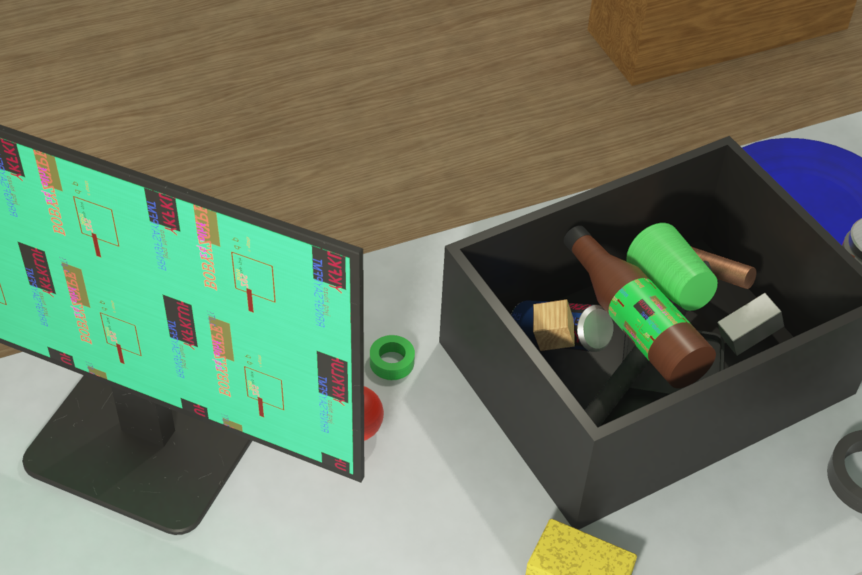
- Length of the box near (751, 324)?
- 7 centimeters.
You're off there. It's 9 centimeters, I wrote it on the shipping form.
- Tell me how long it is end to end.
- 9 centimeters.
